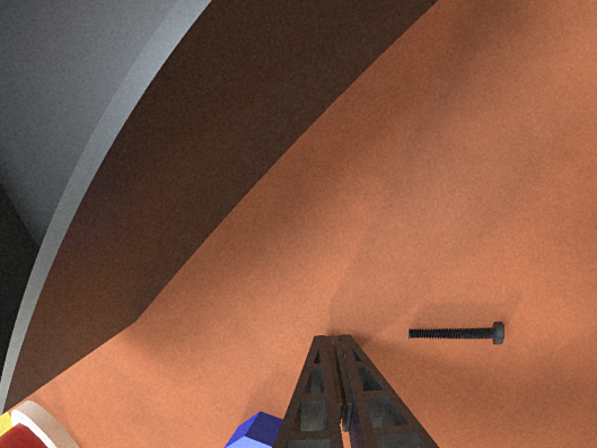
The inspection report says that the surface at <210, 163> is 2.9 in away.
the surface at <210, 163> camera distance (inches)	2.9
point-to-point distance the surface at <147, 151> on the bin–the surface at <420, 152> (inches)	3.2
